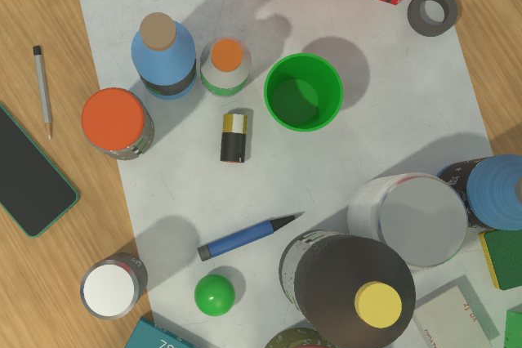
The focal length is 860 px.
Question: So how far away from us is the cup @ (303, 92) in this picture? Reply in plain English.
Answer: Estimated at 93 centimetres.

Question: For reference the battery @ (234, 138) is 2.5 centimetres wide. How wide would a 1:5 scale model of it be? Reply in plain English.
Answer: It works out to 0.5 centimetres.

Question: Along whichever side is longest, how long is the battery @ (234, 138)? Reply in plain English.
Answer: 5.1 centimetres end to end.

